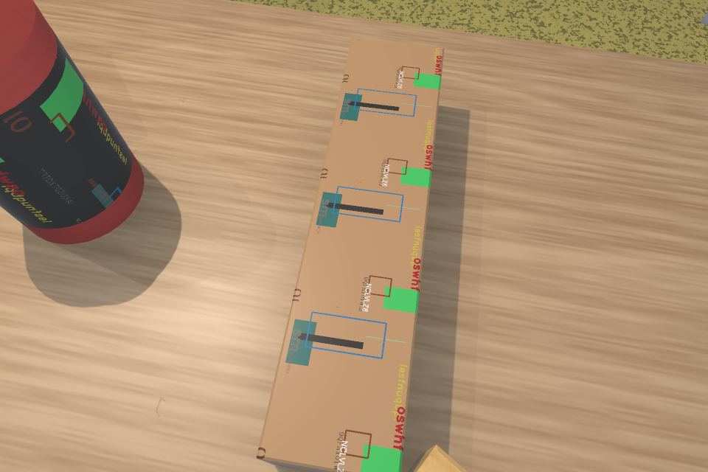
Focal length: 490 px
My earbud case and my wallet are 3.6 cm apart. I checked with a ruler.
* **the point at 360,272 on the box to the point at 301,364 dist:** 3.9 cm
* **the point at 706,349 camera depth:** 20.5 cm
